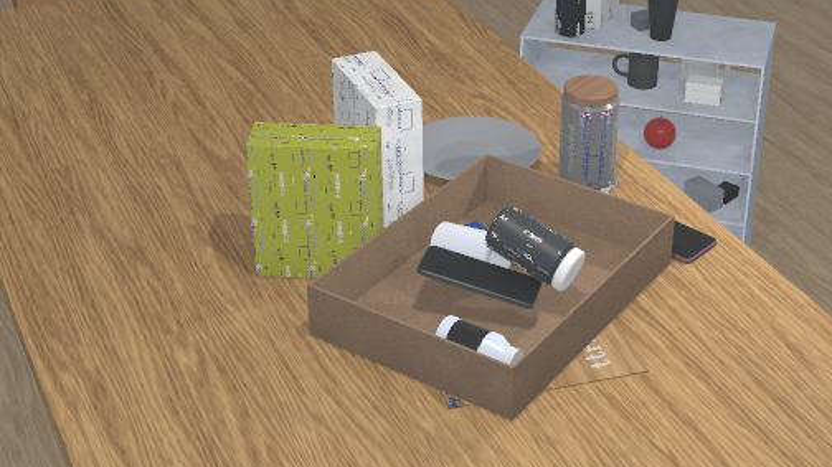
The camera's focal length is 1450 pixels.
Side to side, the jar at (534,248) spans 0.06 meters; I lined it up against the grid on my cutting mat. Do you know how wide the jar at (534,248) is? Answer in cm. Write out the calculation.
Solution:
True size = 6.0 cm (as stated)
No estimate is needed, so the answer is 6.0 cm.
